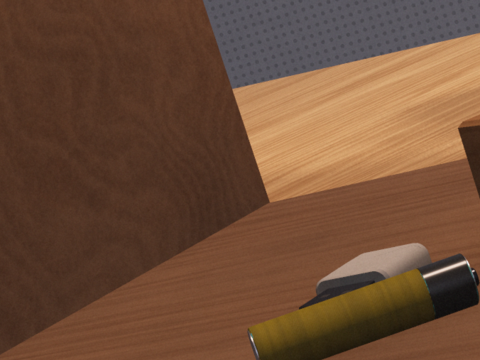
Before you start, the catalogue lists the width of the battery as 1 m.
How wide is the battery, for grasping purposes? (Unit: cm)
I think there's been a mix-up: it looks like 1 cm, not 1 m.

